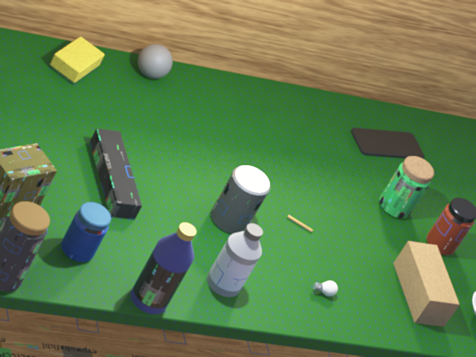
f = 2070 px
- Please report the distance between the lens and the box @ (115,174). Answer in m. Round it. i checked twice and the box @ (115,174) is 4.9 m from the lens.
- 4.9 m
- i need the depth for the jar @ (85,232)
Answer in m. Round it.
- 4.6 m
